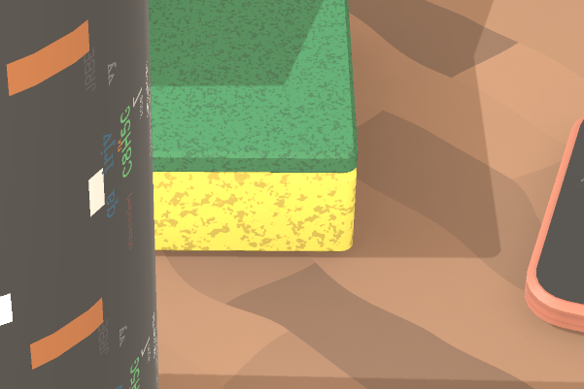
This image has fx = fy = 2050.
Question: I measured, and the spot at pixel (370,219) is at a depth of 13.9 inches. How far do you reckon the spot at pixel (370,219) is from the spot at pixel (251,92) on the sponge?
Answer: about 1.2 inches

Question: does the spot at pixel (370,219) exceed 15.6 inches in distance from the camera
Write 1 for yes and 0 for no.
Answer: 0

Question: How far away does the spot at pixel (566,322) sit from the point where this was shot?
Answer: about 13 inches

